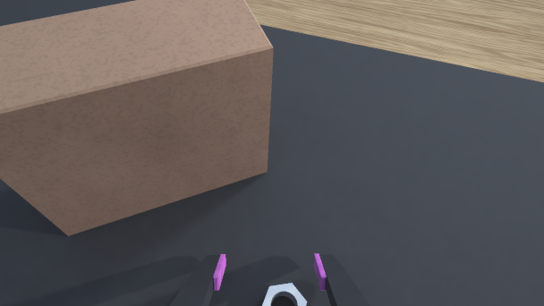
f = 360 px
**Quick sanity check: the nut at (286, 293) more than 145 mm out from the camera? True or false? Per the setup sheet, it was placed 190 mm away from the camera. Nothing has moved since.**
True

